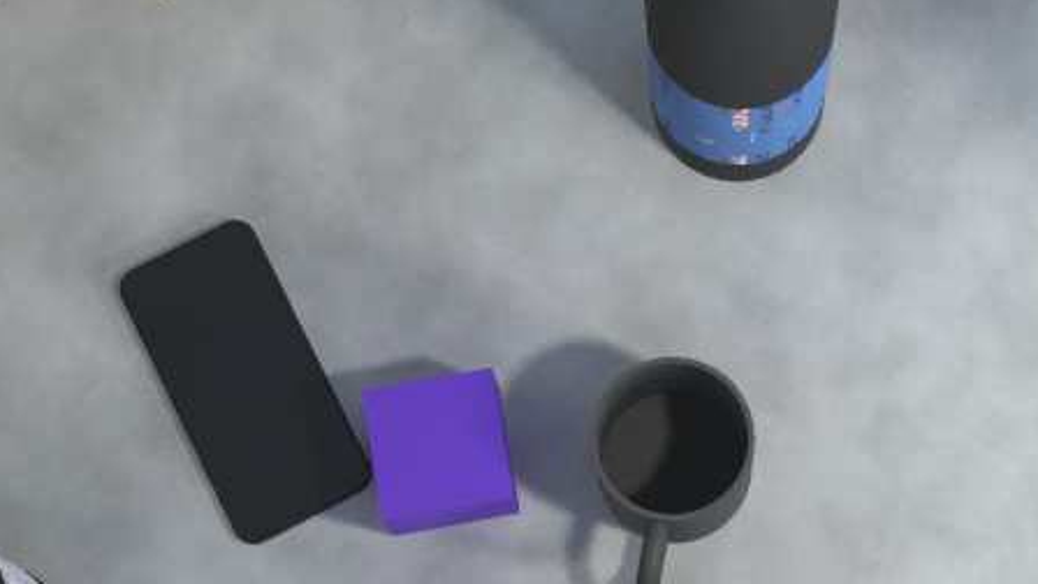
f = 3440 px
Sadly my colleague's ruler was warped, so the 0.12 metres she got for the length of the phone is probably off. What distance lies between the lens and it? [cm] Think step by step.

True size ≈ 15.0 cm
Endpoints: (178, 249), (312, 517)
Size in the image = √((312 - 178)² + (517 - 249)²) = 300 px
Distance from the camera = focal length × true size / size in the image = 3440 × 15.0 / 300 = 172.0 cm
